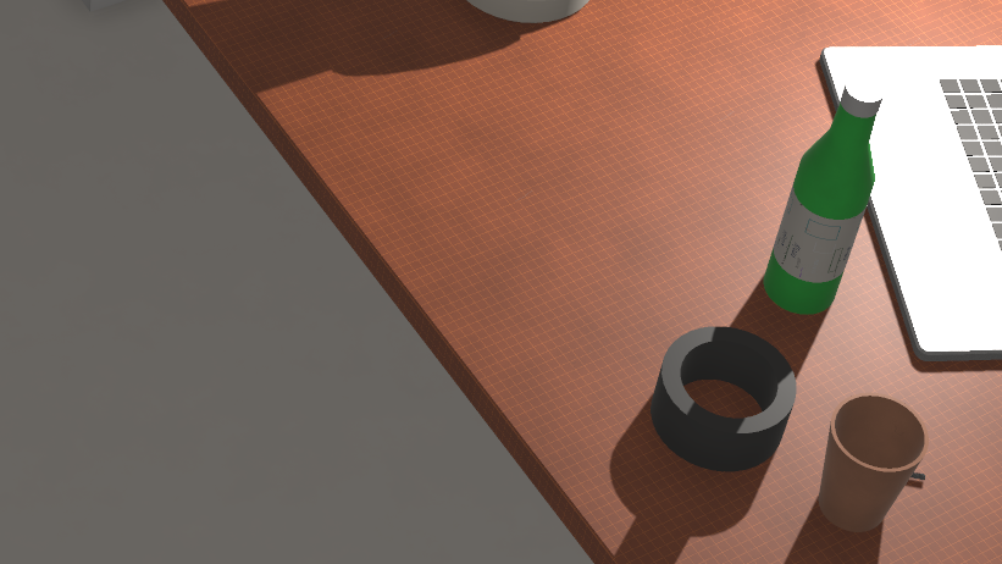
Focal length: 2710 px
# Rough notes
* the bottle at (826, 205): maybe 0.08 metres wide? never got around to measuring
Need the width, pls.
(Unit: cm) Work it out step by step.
Depth ≈ 211.9 cm
Opposite edges: (793, 181), (865, 205)
Span in the image = sqrt((865 - 793)^2 + (205 - 181)^2) = 76 px
Real span = depth * span in the image / focal length = 211.9 * 76 / 2710 = 5.9 cm
